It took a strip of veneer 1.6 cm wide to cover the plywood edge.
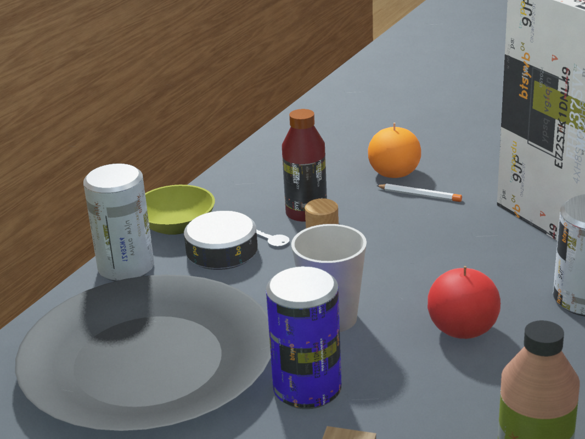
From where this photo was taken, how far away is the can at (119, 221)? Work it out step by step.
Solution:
Physical size ~ 13.0 cm
Opposite edges: (110, 164), (129, 277)
Size in the image = sqrt((129 - 110)**2 + (277 - 164)**2) = 115 px
Focal length ~ 1060 px
Depth = focal length * physical size / size in the image = 1060 * 13.0 / 115 = 119.8 cm
